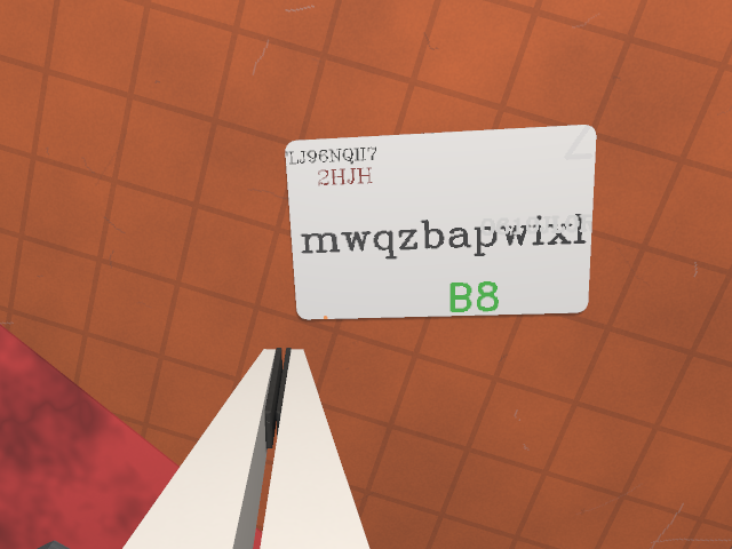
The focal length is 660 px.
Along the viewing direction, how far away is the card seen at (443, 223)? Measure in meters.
0.192
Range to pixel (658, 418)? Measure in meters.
0.206
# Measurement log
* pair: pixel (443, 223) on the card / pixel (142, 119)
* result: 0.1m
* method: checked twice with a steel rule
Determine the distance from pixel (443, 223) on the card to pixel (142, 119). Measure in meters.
0.1
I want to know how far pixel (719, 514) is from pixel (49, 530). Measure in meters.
0.241
